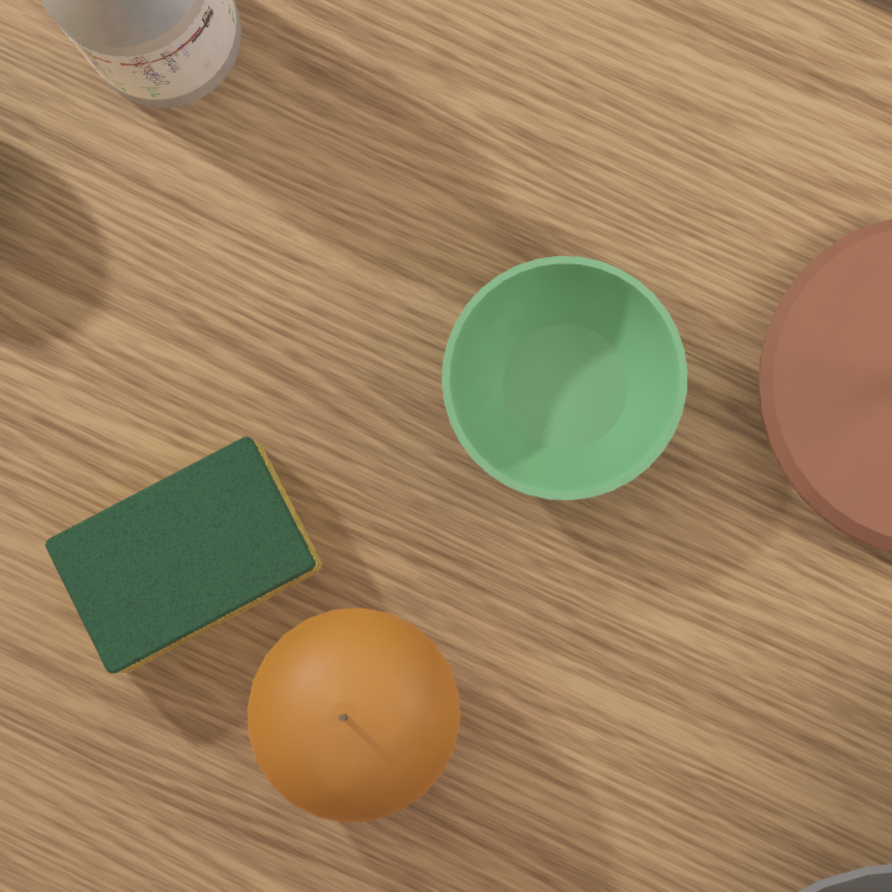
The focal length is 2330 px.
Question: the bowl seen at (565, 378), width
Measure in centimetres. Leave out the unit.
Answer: 9.5

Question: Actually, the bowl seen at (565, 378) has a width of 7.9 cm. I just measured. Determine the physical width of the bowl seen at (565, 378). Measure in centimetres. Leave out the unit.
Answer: 7.9

